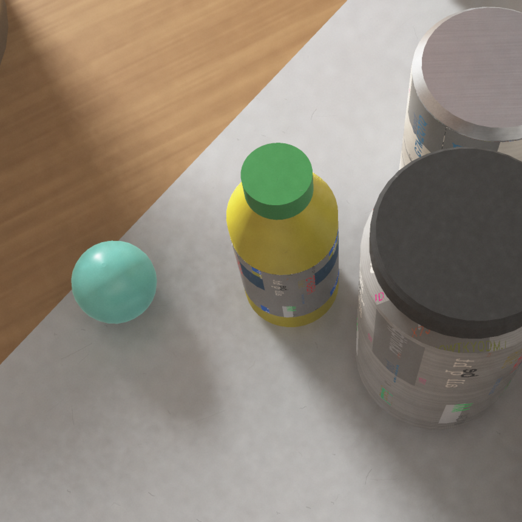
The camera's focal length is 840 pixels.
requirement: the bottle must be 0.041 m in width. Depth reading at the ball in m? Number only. 0.415
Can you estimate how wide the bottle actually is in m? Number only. 0.049
